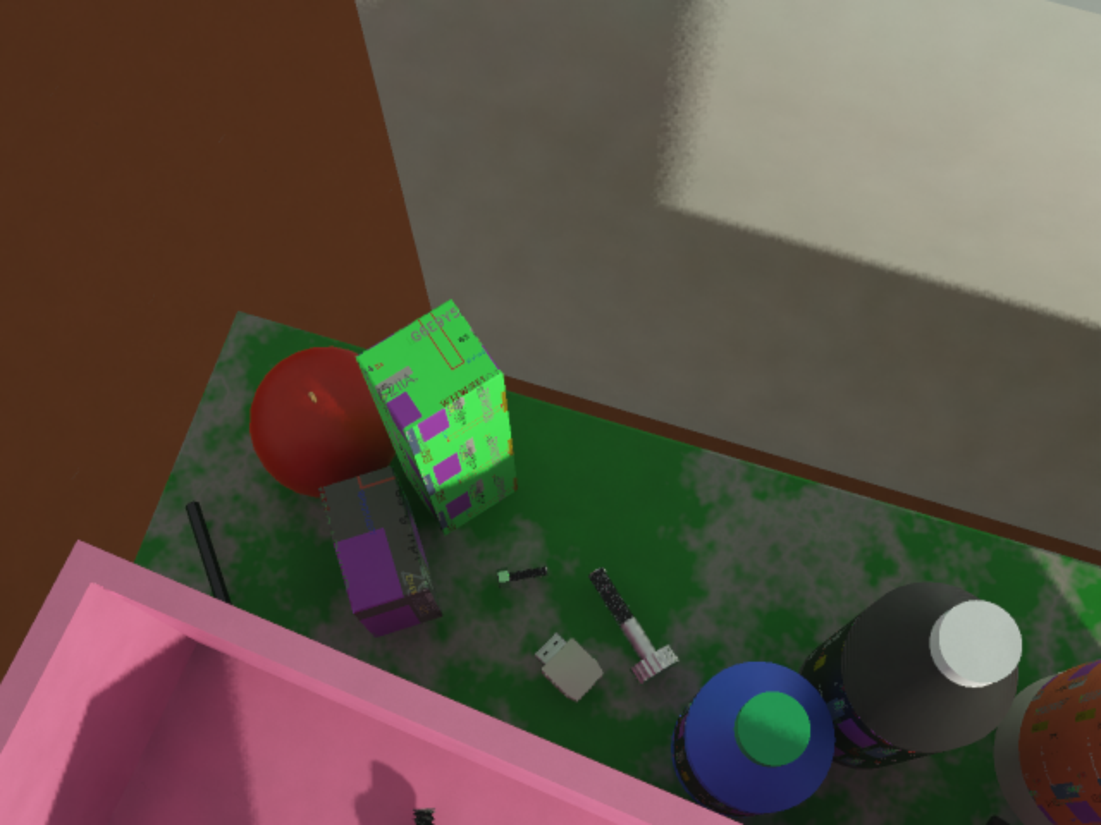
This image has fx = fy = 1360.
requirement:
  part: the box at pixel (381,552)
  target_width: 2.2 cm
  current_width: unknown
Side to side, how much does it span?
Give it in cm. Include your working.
Depth ≈ 64.1 cm
Edge pixels: (338, 565), (419, 541)
Apparent size = √((419 − 338)² + (565 − 541)²) = 84 px
True size = depth × apparent size / focal length = 64.1 × 84 / 1360 = 4.0 cm
